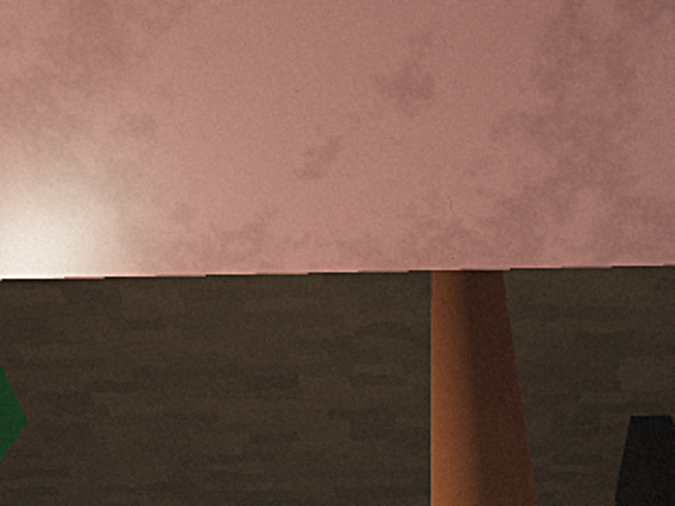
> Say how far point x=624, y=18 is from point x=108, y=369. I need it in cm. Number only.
165.2
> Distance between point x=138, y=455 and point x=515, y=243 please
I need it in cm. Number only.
176.7
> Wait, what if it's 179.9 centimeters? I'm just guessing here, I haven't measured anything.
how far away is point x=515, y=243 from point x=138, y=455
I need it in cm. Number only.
176.7
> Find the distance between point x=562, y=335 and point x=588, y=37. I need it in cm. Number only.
133.6
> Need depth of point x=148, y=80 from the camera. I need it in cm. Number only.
32.9
